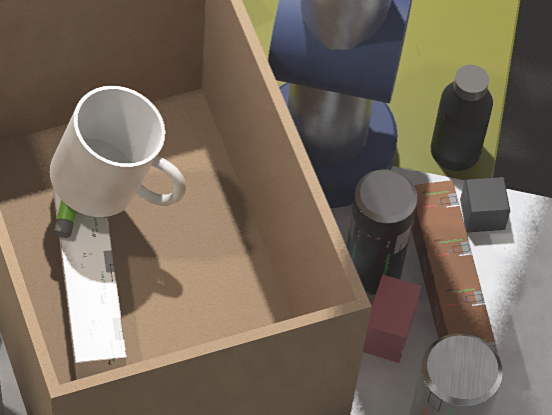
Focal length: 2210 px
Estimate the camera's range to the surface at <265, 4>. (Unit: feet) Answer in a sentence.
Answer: Along the camera's viewing axis, the surface at <265, 4> is 7ft out.
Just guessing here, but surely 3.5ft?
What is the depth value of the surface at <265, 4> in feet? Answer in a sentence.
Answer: The z-distance from the camera to the surface at <265, 4> is 7ft.
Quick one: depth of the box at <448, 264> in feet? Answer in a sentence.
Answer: The range from the camera to the box at <448, 264> is 6.4ft.
